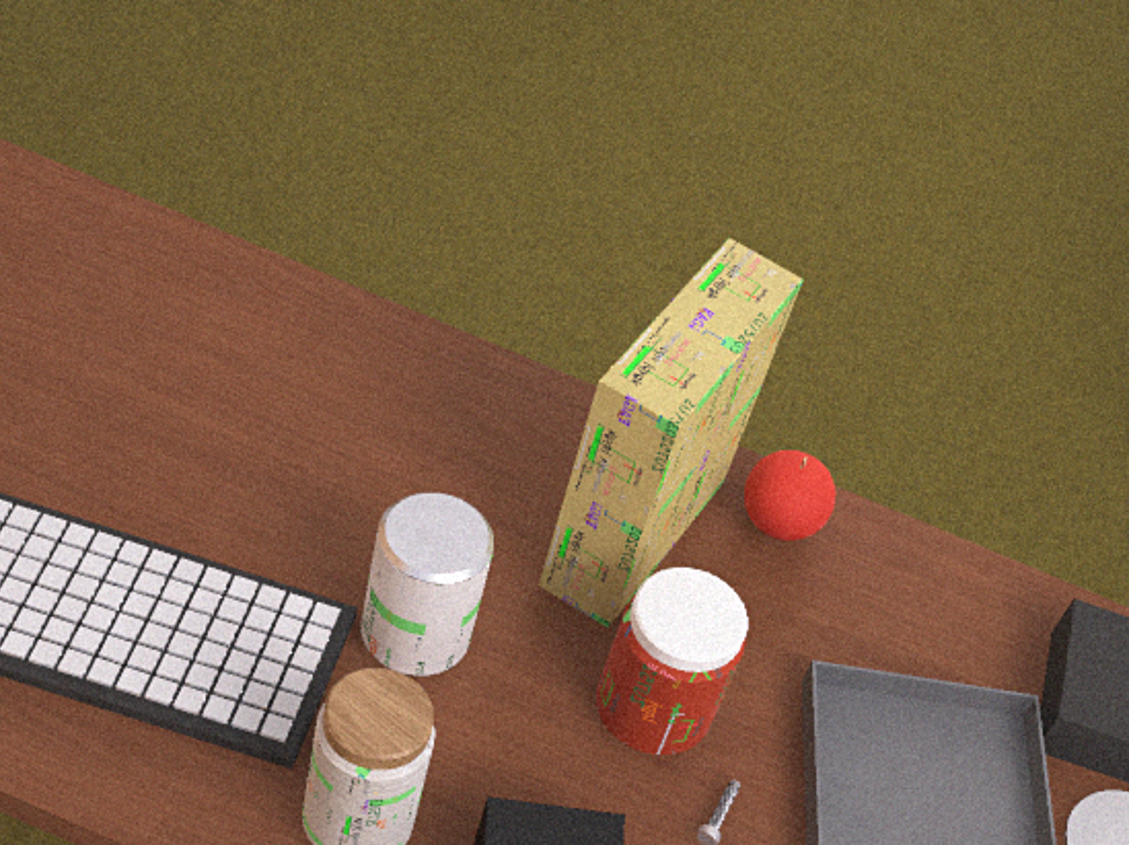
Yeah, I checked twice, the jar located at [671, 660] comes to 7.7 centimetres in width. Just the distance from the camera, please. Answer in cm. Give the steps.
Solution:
Real span: about 7.7 cm (given)
Opposite edges: (616, 640), (729, 682)
Apparent span = sqrt((729 - 616)^2 + (682 - 640)^2) = 121 px
Focal length: about 1900 px
Distance from the camera = focal length * real span / apparent span = 1900 * 7.7 / 121 = 120.9 cm
